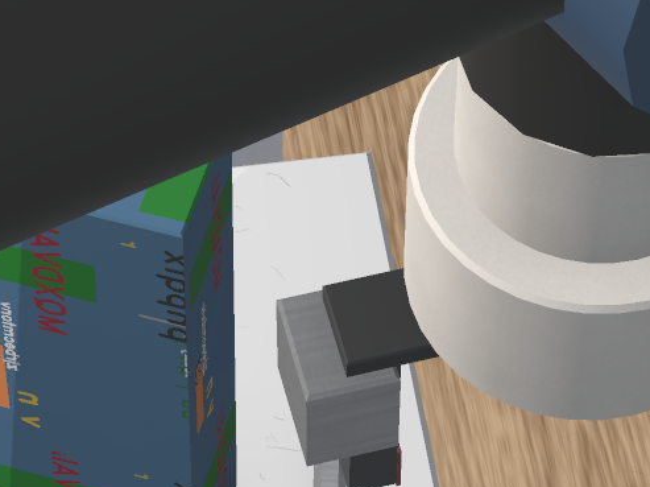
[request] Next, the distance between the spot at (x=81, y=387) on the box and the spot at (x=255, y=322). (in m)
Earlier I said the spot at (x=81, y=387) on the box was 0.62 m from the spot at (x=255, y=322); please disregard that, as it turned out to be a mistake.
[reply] 0.14
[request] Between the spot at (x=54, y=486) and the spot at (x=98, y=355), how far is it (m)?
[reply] 0.07
